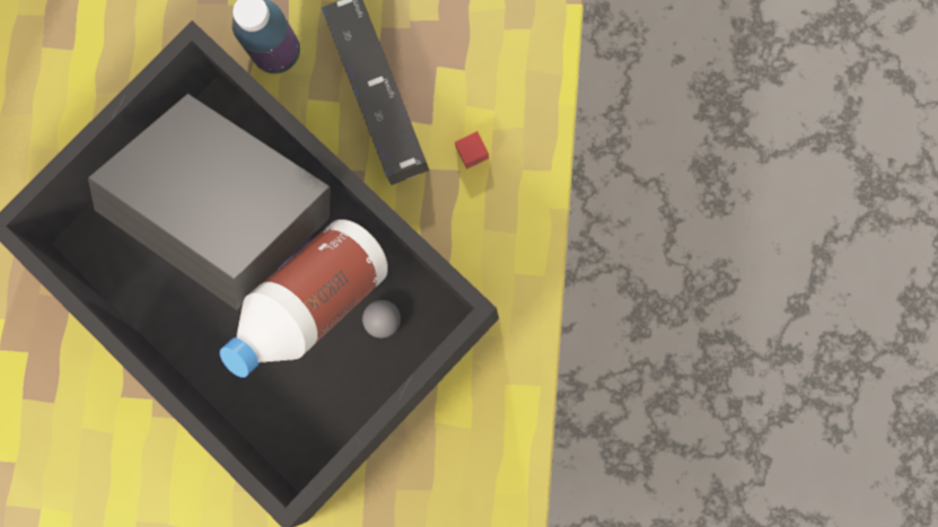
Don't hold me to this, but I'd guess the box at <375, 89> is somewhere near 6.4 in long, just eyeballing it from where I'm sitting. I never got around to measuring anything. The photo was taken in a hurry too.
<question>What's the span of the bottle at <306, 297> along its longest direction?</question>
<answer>Looks like 6.6 in.</answer>
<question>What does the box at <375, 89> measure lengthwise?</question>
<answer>7.3 in, roughly.</answer>
